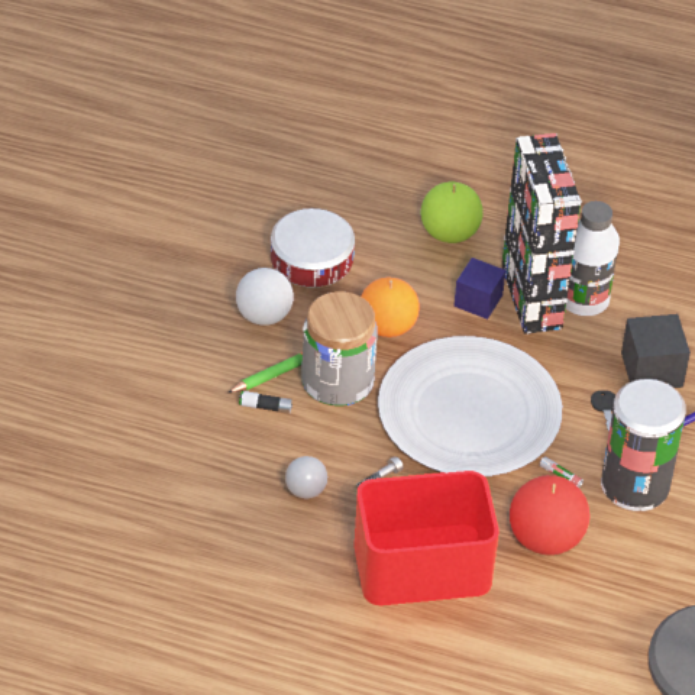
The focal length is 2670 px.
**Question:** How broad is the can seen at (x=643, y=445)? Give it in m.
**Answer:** roughly 0.06 m

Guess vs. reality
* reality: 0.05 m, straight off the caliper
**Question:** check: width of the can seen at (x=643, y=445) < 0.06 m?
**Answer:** yes

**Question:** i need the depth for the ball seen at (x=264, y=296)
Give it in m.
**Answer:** roughly 2.1 m

